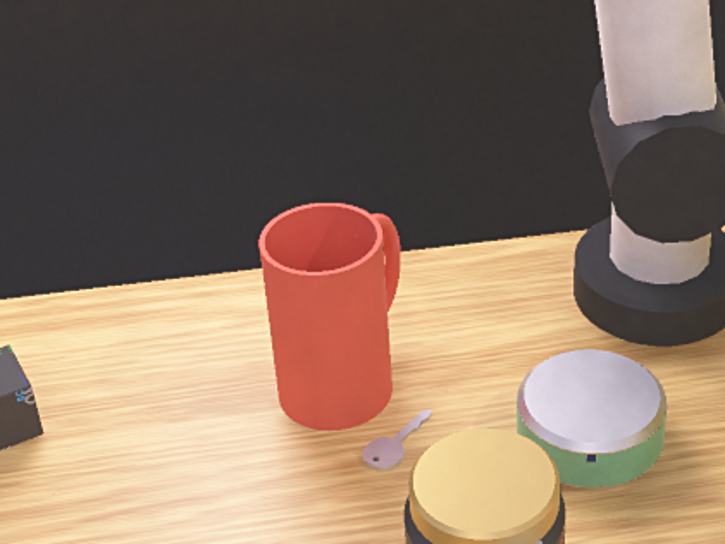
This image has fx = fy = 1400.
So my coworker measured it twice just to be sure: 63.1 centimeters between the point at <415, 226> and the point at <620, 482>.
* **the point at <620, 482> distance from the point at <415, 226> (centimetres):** 63.1
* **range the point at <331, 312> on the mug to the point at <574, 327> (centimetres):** 21.2
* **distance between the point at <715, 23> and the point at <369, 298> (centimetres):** 64.2
